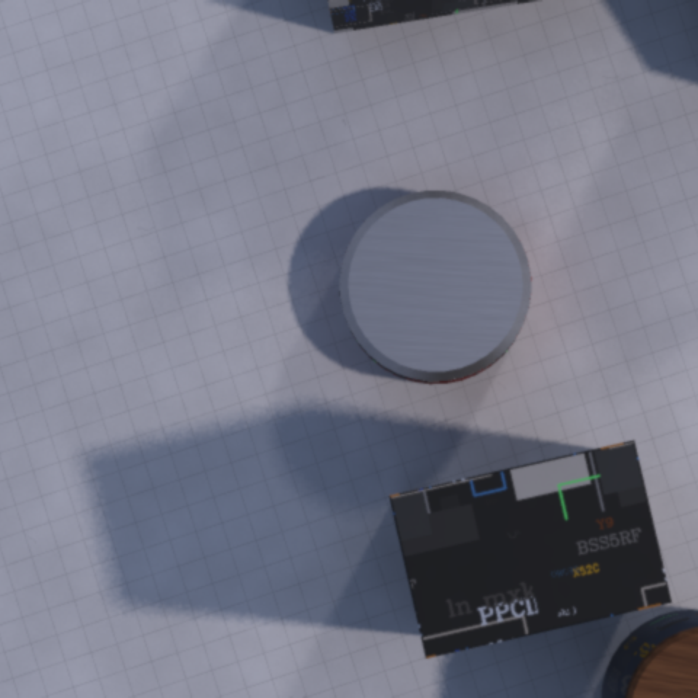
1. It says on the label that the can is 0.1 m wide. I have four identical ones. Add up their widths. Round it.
Going by the figure you gave, it's 0.4 m.
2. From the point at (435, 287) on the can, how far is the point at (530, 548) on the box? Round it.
0.21 m
